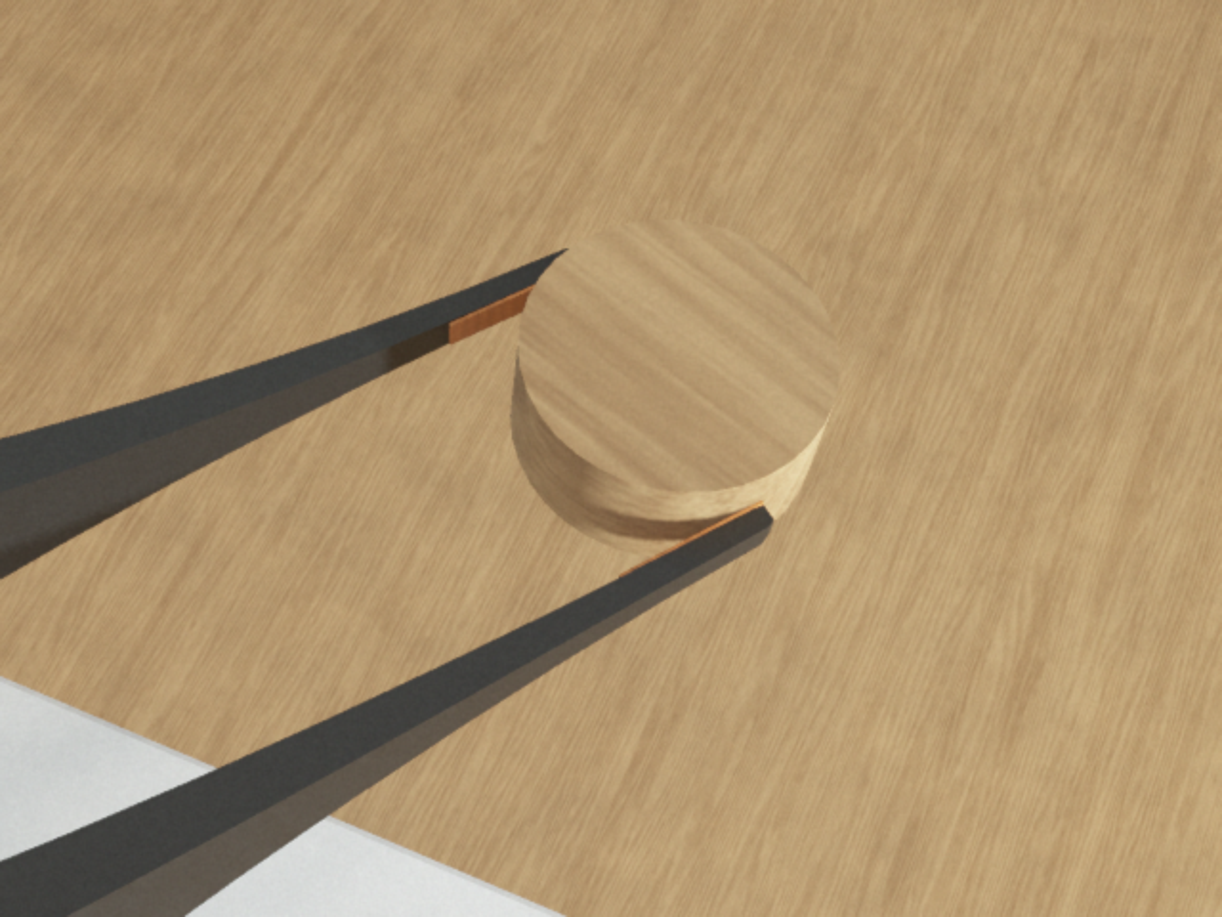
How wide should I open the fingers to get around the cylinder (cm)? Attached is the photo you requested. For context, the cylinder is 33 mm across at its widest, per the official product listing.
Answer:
3.3
